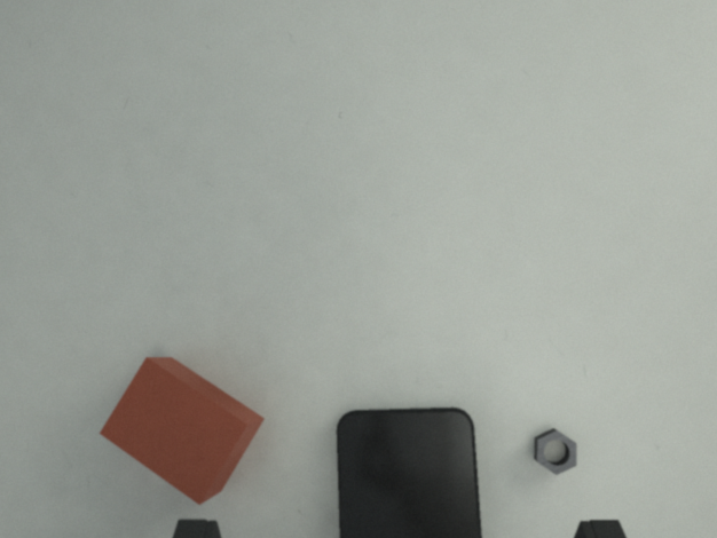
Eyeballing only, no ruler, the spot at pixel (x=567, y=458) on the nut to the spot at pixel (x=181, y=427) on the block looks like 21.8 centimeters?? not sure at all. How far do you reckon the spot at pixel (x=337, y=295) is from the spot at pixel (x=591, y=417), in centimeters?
around 15.1 cm

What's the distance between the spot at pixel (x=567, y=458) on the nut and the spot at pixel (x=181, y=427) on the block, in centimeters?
around 20 cm

